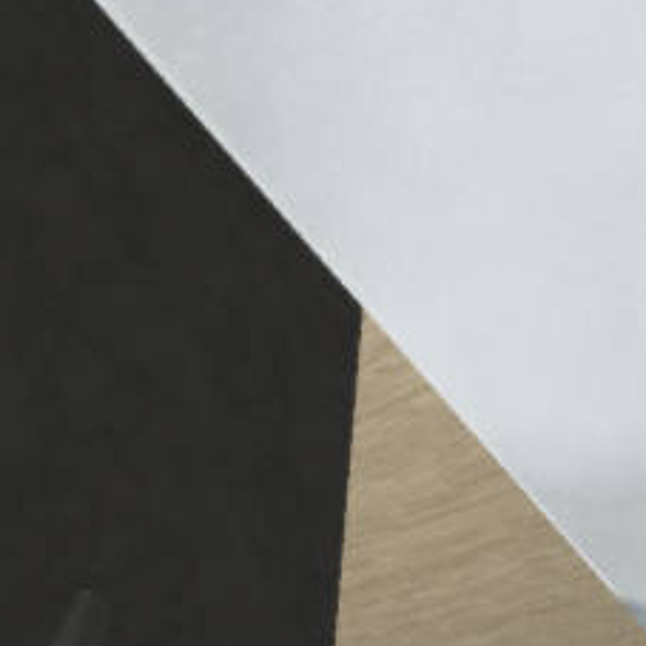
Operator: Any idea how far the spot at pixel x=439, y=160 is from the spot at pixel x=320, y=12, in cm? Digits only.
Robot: 1.8
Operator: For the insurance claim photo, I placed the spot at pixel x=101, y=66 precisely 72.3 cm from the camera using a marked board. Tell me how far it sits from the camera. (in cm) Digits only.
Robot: 72.3
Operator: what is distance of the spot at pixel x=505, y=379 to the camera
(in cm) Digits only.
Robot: 9.9
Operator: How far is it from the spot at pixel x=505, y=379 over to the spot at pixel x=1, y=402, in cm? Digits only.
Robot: 41.9
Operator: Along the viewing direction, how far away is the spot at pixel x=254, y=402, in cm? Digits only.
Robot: 66
